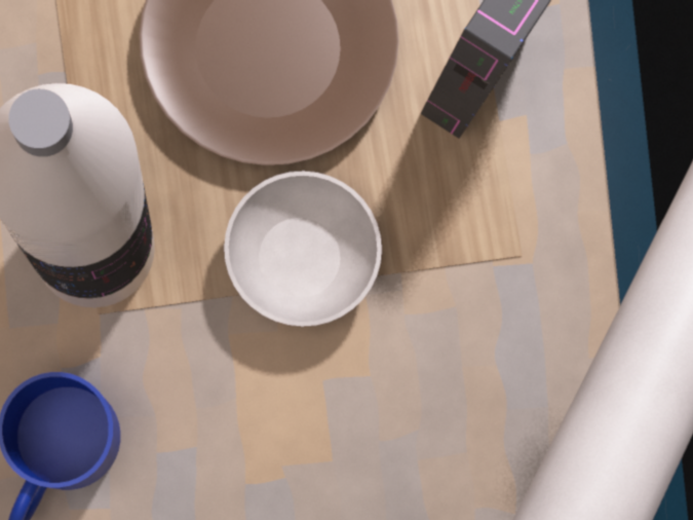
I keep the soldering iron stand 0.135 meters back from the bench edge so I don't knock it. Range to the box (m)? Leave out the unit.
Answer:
0.827
